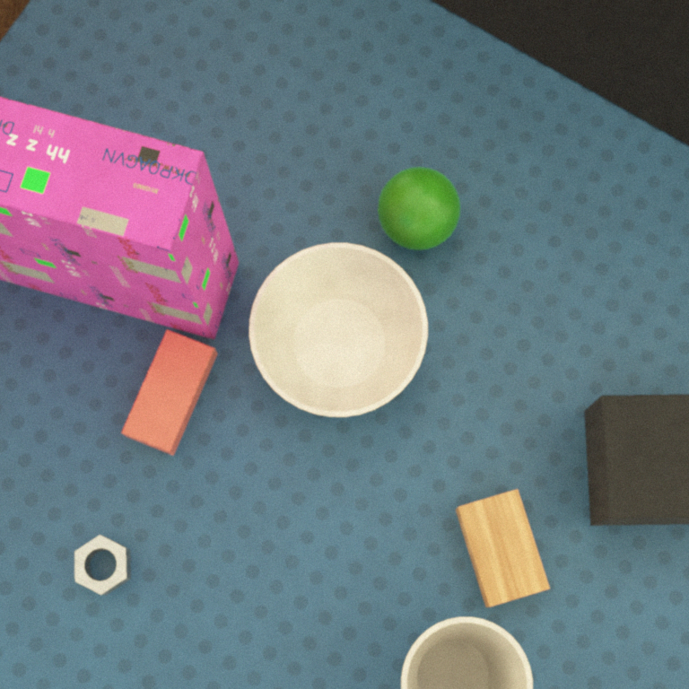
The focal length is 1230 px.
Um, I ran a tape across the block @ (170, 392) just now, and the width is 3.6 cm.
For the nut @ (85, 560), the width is 3.4 cm.
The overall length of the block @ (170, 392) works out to 7.3 cm.
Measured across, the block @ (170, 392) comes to 3.6 cm.
